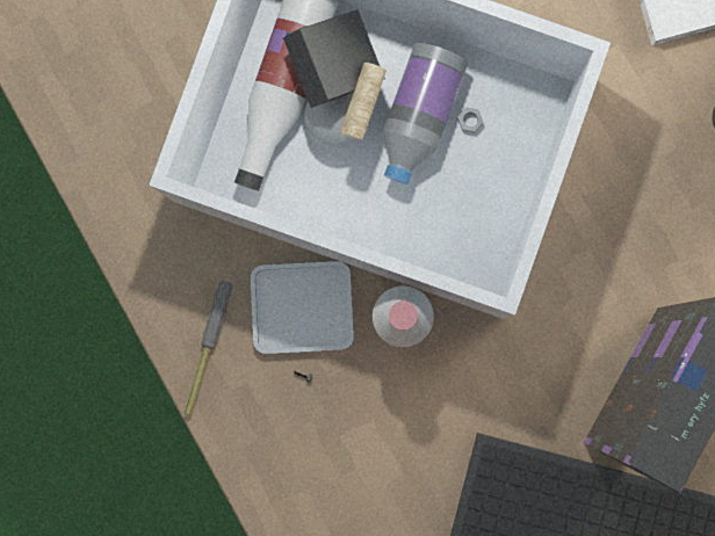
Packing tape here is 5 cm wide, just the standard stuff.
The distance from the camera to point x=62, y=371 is 243 cm.
